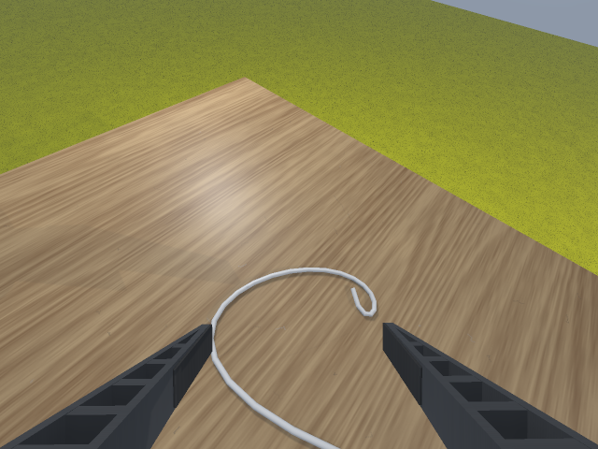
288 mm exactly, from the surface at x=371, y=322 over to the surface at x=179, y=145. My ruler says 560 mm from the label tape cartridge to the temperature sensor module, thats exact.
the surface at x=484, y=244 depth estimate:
228 mm
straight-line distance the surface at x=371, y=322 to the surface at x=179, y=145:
288 mm
